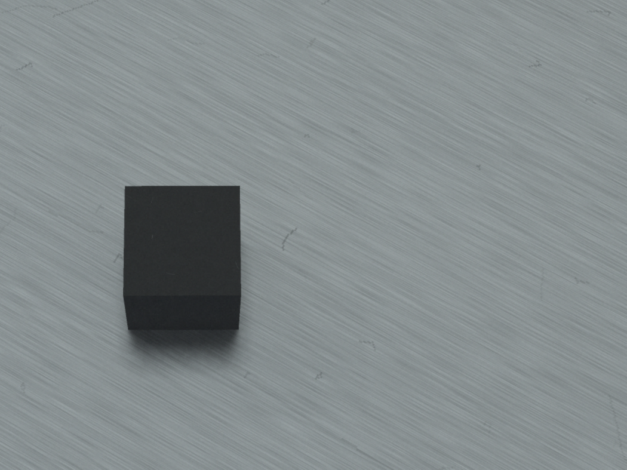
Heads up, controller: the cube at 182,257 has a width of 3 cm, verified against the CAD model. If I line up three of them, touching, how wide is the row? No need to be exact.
9 cm
